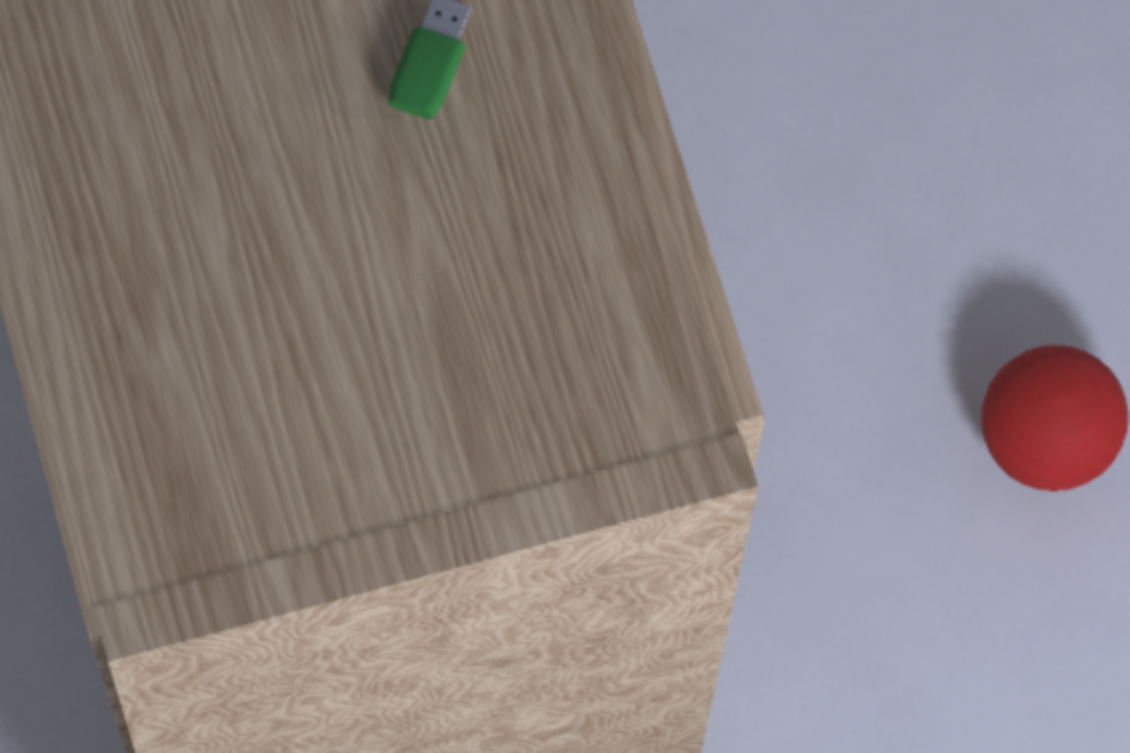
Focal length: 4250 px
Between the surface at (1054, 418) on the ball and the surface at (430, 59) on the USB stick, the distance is 0.67 m.
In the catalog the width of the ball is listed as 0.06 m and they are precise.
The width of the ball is 0.06 m.
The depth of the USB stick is 1.2 m.
